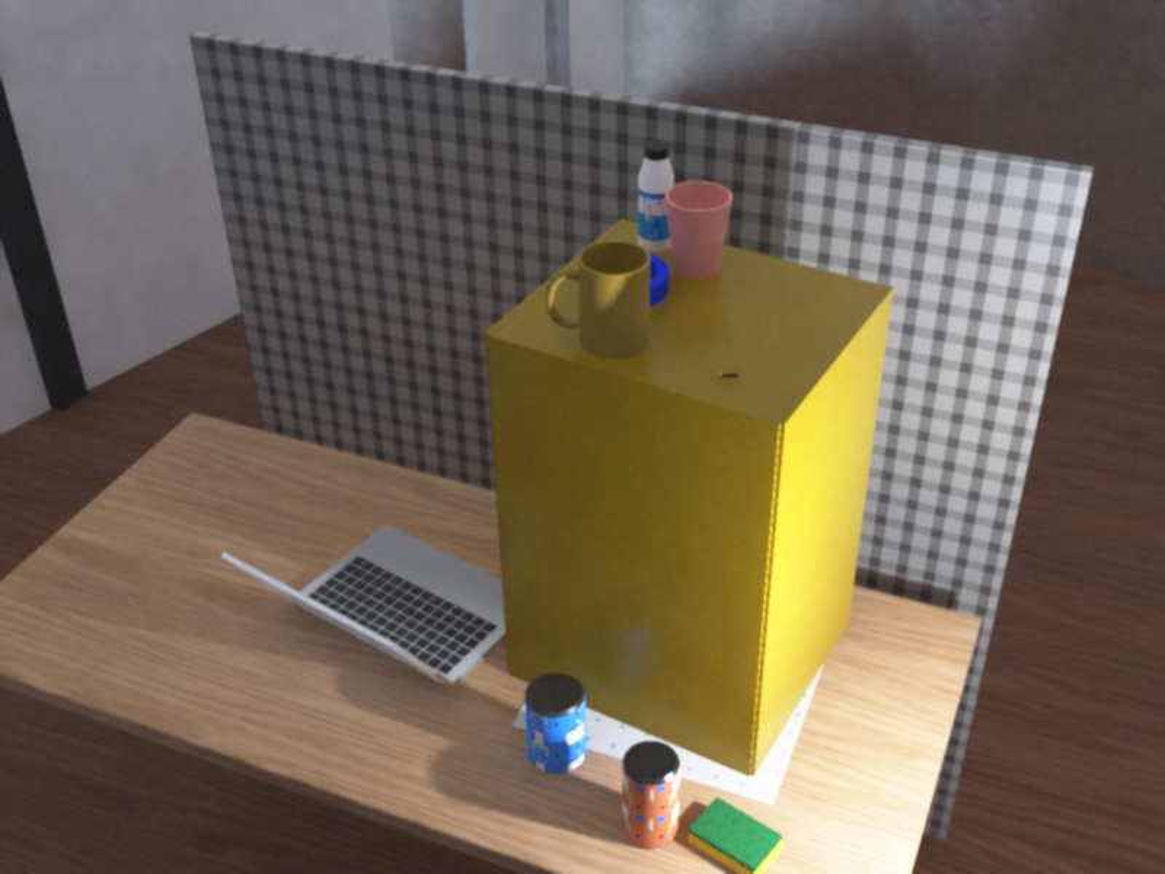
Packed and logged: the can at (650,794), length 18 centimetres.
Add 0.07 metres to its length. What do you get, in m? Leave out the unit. 0.25
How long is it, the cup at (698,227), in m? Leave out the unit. 0.16
